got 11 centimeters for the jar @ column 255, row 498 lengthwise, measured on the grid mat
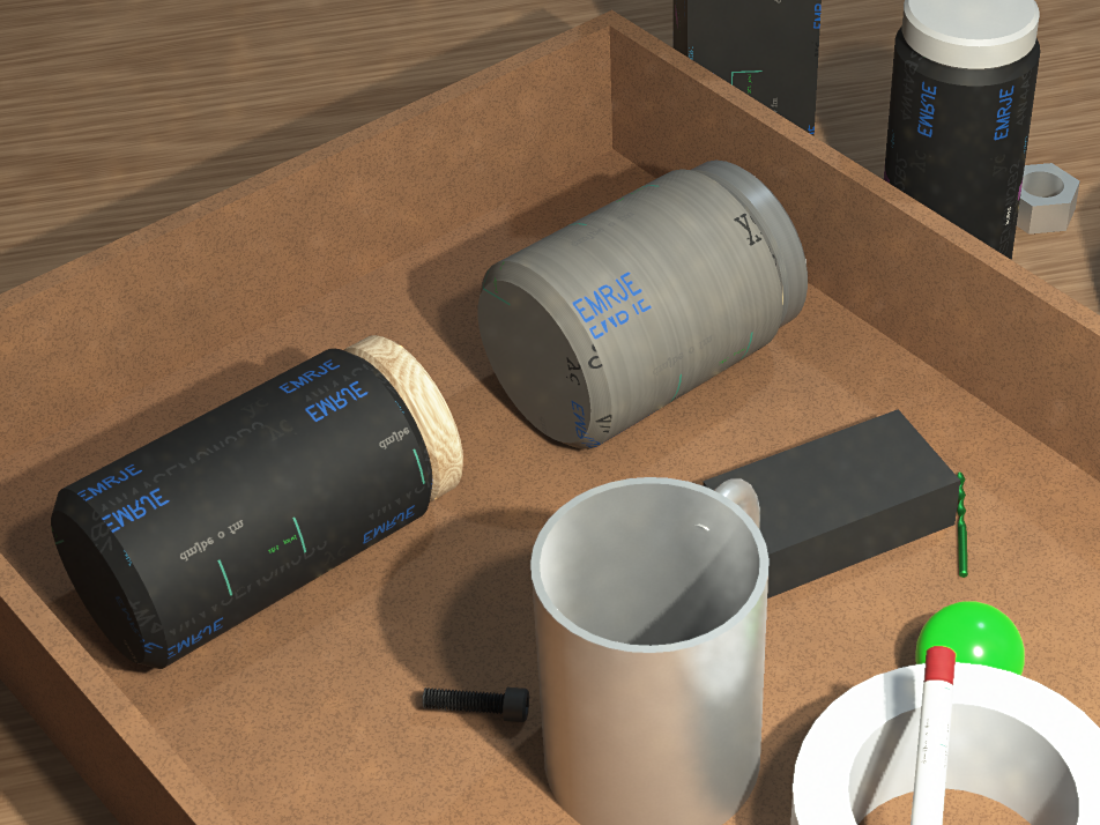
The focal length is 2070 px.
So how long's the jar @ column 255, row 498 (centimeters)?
11 centimeters
